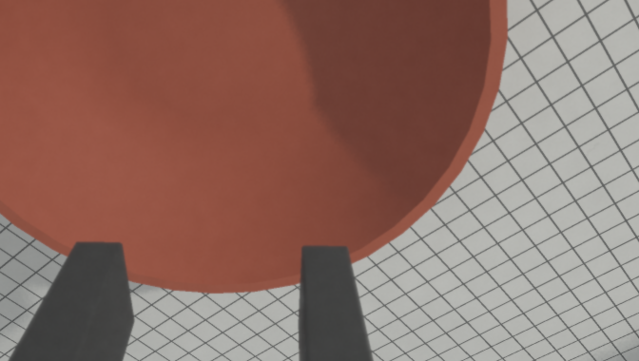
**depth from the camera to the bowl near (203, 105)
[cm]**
Somewhere near 14.5 centimetres.

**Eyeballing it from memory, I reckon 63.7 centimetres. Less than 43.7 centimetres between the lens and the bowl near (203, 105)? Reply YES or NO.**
YES

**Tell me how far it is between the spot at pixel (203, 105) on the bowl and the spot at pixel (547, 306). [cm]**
I'd say 13 centimetres.

